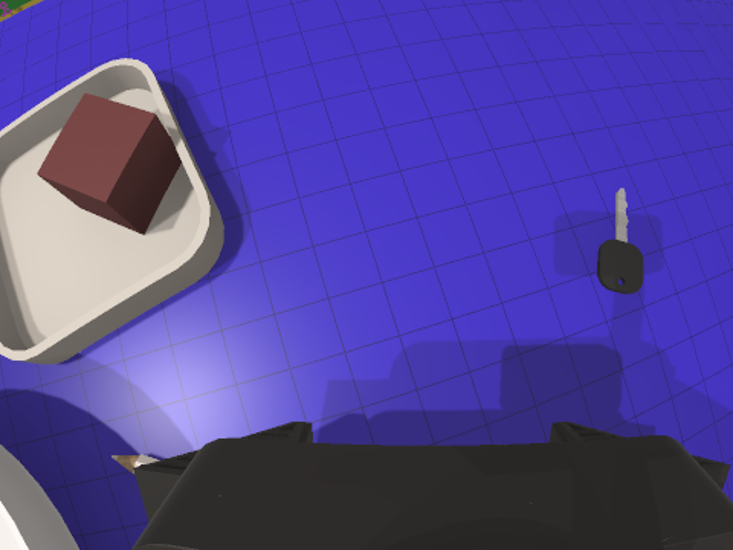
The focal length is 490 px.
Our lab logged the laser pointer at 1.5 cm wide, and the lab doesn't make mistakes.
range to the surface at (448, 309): 21 cm
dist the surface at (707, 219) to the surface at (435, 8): 19 cm
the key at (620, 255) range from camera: 21 cm
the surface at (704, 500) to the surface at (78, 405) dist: 23 cm
